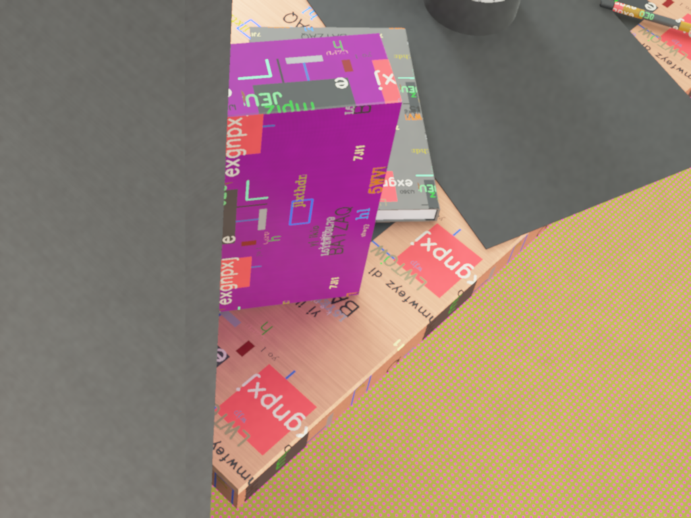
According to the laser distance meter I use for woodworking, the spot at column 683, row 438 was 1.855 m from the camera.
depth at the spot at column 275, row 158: 0.687 m
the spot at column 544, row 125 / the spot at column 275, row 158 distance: 0.35 m
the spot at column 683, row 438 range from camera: 1.855 m
